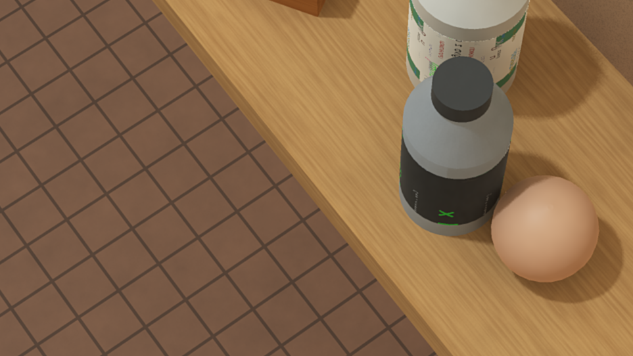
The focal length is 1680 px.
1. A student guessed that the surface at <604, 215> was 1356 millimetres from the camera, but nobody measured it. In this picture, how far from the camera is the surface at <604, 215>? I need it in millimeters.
923
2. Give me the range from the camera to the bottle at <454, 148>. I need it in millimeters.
835
